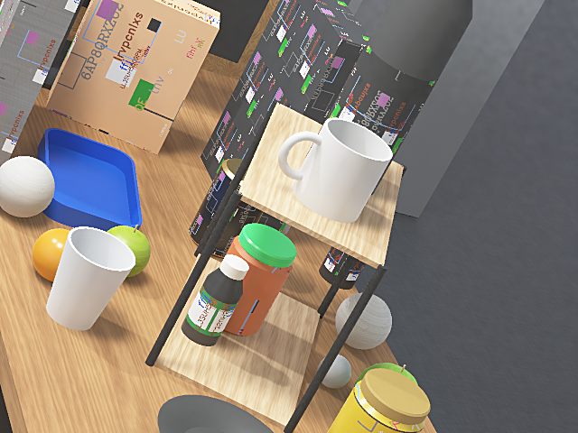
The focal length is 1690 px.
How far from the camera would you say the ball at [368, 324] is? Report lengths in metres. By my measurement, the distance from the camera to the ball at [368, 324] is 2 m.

2 m

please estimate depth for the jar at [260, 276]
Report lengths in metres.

1.88 m

